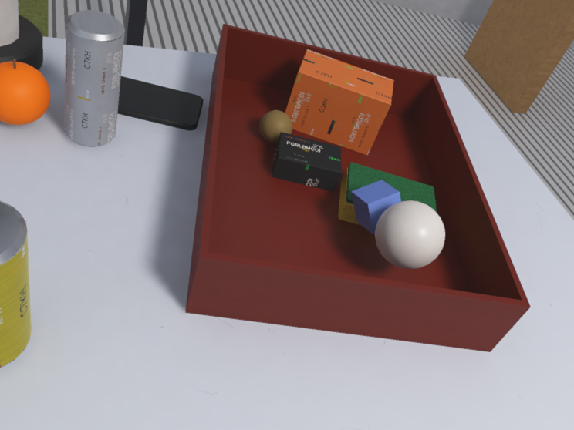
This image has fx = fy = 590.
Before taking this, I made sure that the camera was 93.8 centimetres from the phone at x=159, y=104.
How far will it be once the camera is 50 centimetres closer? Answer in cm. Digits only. 43.8
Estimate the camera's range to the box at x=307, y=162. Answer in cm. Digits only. 87.8
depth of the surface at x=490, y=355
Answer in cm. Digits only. 76.1
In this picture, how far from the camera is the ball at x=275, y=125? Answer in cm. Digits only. 92
